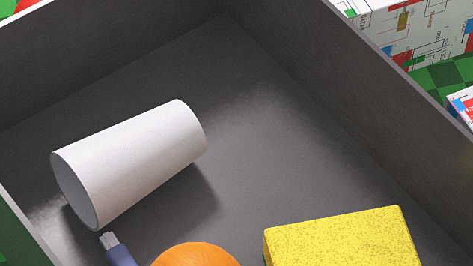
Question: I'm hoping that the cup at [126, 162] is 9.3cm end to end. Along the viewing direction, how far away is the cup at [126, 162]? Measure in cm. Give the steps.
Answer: Physical size ≈ 12.4 cm
Opposite edges: (65, 197), (192, 112)
Size in the image = √((192 − 65)² + (197 − 112)²) = 153 px
Focal length ≈ 1180 px
Distance from the camera = focal length × physical size / size in the image = 1180 × 12.4 / 153 = 95.6 cm
